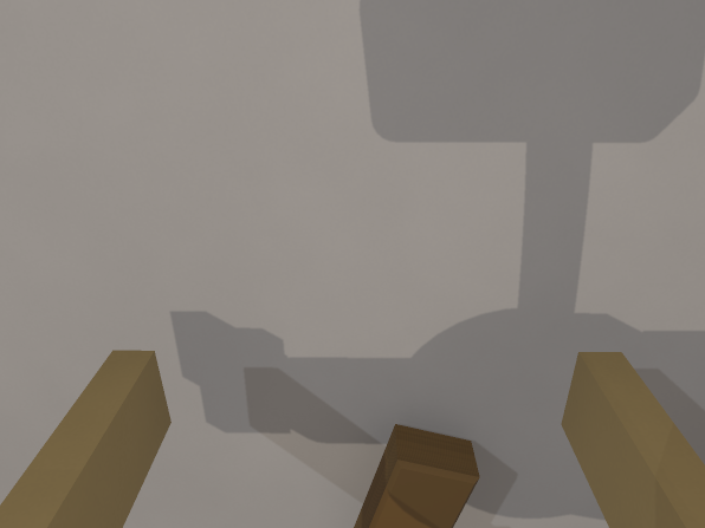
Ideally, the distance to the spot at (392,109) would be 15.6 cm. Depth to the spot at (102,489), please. I'd say 10 cm.
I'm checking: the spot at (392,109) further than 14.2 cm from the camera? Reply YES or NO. NO.
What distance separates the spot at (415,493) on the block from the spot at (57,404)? The distance is about 11.7 cm.
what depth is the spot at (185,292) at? Estimated at 14.5 cm.
